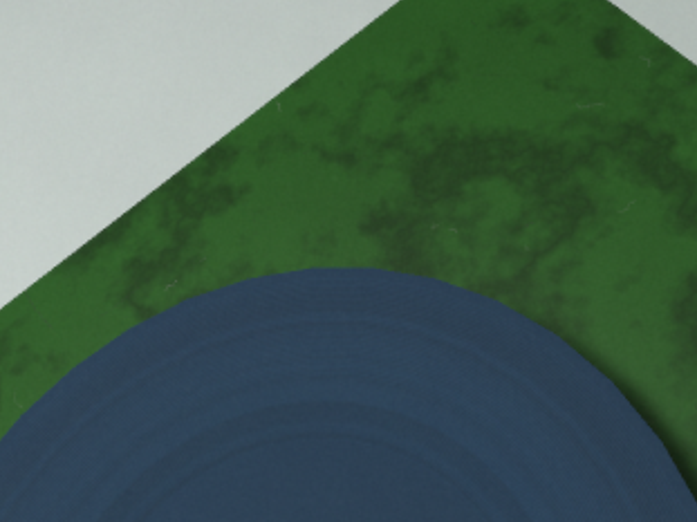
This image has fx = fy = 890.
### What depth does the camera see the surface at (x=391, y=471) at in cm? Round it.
about 25cm

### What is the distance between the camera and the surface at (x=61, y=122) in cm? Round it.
about 37cm

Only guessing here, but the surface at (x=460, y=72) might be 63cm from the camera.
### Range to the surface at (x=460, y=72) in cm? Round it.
about 31cm

